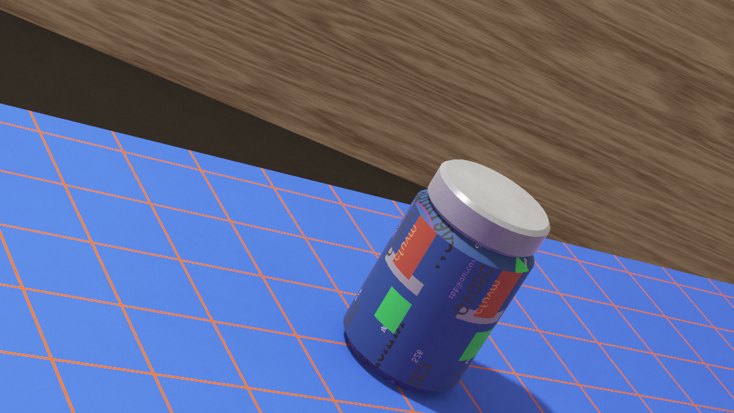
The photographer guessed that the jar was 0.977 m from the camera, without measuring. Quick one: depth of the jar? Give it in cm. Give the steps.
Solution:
True size: about 10.7 cm
Edge pixels: (385, 379), (506, 177)
Apparent size = sqrt((506 - 385)^2 + (379 - 177)^2) = 235 px
Focal length: about 1630 px
Depth = focal length * true size / apparent size = 1630 * 10.7 / 235 = 74.2 cm
